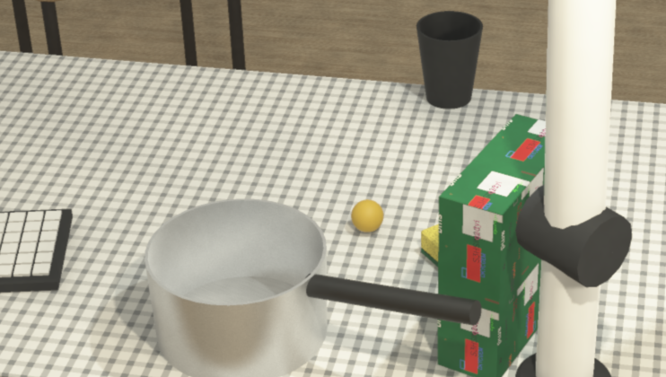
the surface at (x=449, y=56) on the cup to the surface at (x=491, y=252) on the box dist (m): 0.49
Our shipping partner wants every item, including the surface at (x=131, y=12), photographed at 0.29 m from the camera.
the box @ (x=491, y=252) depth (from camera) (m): 1.32
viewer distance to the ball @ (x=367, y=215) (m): 1.59
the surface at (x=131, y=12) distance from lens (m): 3.9
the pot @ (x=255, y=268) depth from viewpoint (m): 1.54
